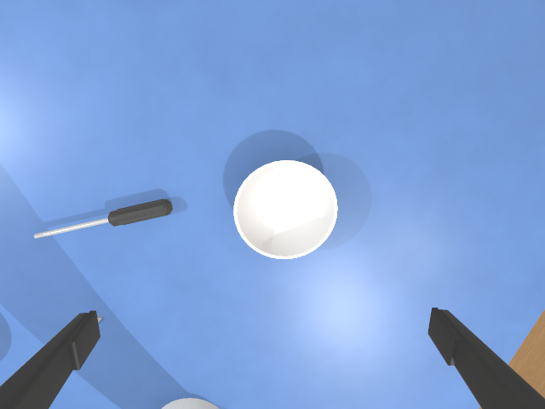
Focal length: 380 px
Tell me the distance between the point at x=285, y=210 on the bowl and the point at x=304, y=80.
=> 12.6cm
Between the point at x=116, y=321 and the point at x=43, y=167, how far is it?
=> 17.9cm
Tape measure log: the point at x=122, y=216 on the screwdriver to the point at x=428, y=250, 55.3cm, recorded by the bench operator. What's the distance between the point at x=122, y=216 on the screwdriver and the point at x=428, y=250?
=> 55.3cm
